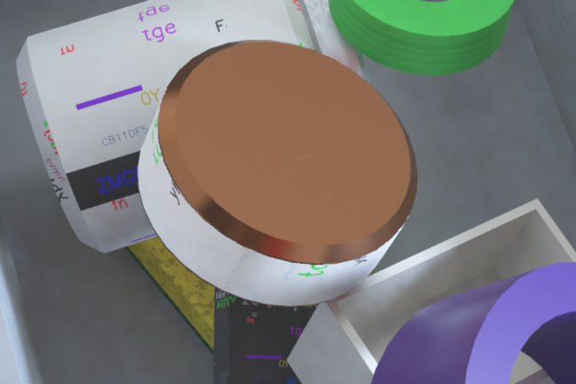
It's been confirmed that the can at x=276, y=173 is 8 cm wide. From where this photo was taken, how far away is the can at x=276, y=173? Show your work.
Actual size = 8.0 cm (your figure)
Opposite edges: (153, 122), (402, 226)
Size in pixels = √((402 - 153)² + (226 - 122)²) = 270 px
Focal length ≈ 1630 px
Depth = focal length · actual size / size in pixels = 1630 · 8.0 / 270 = 48.3 cm
